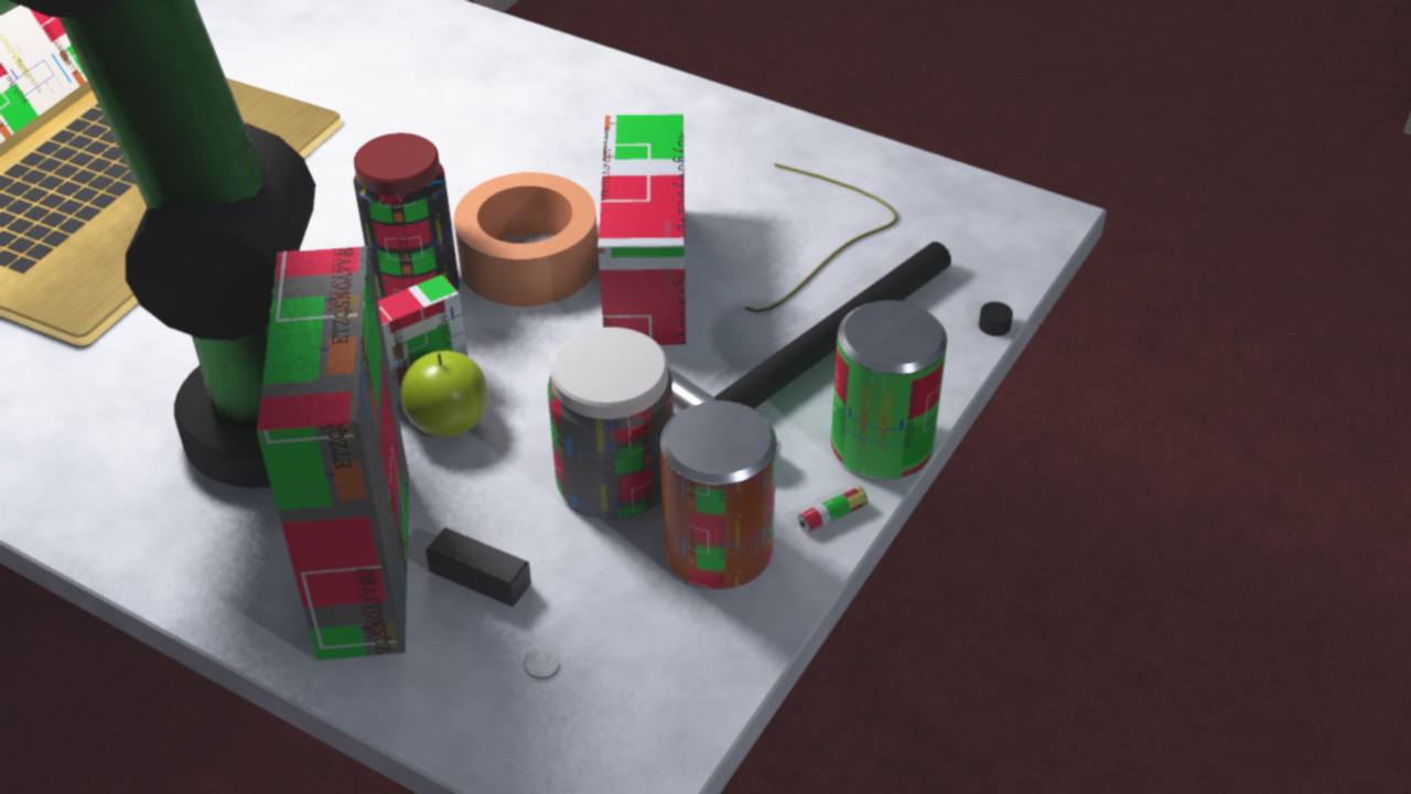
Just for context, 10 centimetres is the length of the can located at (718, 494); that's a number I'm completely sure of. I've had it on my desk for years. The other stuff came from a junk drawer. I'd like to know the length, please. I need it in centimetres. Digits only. 10
